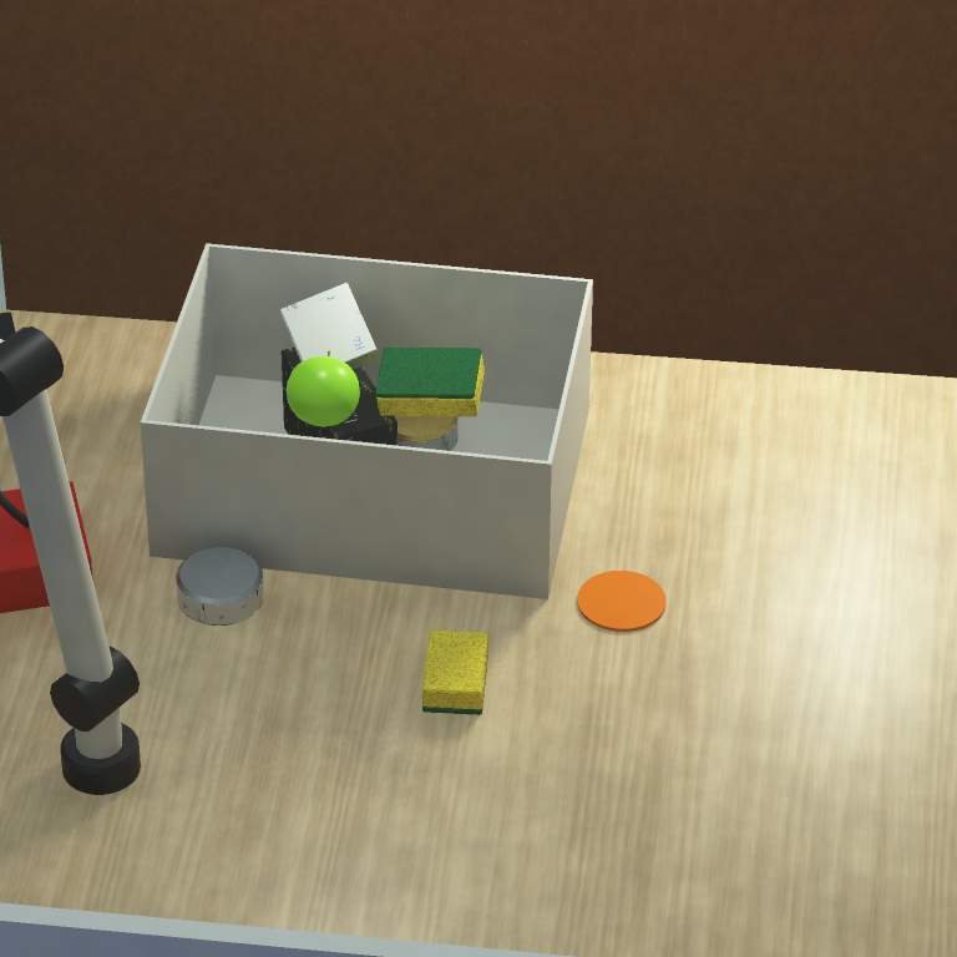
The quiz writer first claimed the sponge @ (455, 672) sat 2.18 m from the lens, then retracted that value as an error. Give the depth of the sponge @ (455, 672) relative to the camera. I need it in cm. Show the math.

Real size ≈ 5.8 cm
Edges: (424, 670), (485, 674)
Apparent size = sqrt((485 - 424)^2 + (674 - 670)^2) = 61 px
Focal length ≈ 3640 px
Depth = focal length * real size / apparent size = 3640 * 5.8 / 61 = 346.1 cm
